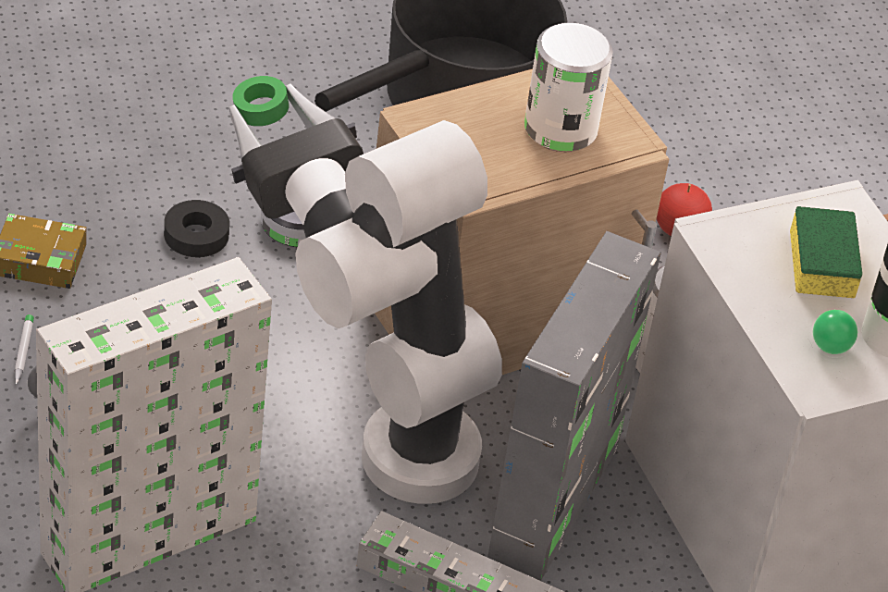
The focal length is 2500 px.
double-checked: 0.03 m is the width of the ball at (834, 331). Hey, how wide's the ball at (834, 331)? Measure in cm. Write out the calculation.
Physical span = 3.0 cm (from the question)
No estimate is needed, so the answer is 3.0 cm.
